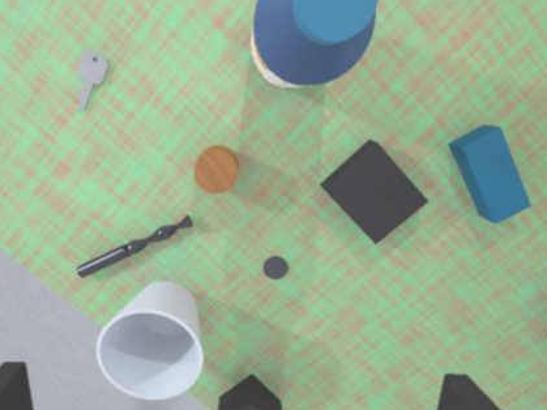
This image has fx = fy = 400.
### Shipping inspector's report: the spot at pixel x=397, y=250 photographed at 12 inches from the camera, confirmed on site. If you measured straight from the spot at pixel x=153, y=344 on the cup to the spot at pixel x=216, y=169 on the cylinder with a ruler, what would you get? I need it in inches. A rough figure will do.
about 6 inches

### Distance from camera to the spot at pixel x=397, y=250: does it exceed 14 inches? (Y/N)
N

